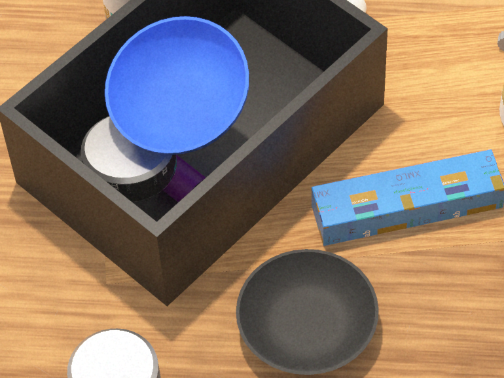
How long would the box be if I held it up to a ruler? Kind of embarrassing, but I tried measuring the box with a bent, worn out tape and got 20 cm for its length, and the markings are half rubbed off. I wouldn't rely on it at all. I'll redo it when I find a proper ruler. The overall length of the box works out to 18 cm.
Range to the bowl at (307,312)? In camera coordinates, the bowl at (307,312) has a depth of 158 cm.
